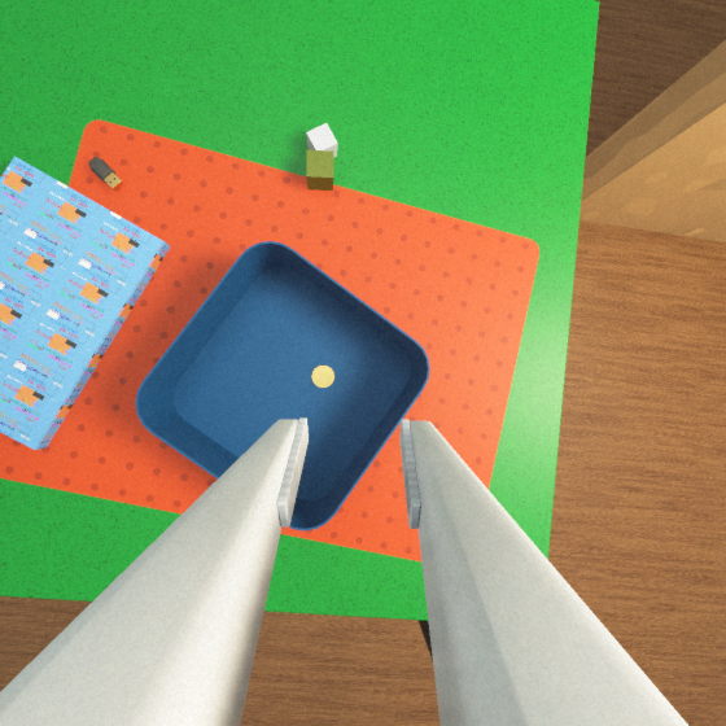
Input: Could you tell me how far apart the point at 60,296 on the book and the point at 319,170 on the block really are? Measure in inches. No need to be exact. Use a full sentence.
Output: A string stretched from the point at 60,296 on the book to the point at 319,170 on the block would measure 11 in.
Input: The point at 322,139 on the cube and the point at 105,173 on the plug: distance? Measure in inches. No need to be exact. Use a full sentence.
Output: The distance from the point at 322,139 on the cube to the point at 105,173 on the plug is 8 in.
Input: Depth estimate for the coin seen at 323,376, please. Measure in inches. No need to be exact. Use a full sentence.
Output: The coin seen at 323,376 has a depth from the camera of 15 in.
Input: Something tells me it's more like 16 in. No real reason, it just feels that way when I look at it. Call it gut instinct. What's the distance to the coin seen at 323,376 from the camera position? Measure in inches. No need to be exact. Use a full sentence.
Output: The depth of the coin seen at 323,376 is 15 in.
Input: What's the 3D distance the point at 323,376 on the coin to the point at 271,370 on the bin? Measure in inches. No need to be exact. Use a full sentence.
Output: The Euclidean distance from the point at 323,376 on the coin to the point at 271,370 on the bin measures 2 in.
